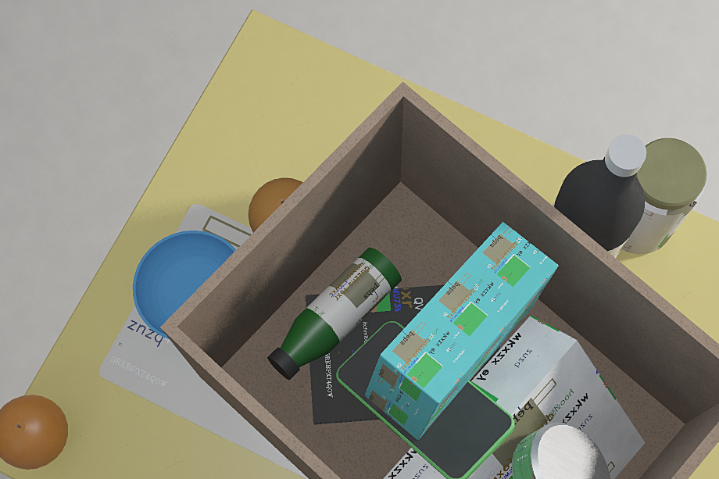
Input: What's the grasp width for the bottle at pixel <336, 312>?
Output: 4.4 centimeters
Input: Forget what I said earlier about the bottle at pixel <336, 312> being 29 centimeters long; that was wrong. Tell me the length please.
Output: 14.8 centimeters
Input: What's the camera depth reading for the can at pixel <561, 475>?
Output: 98.1 centimeters
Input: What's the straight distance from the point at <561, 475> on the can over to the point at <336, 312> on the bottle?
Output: 26.2 centimeters
